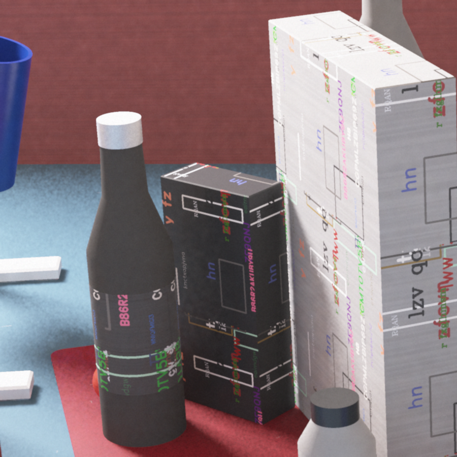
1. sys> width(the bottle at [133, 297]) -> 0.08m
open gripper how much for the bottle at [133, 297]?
0.08m
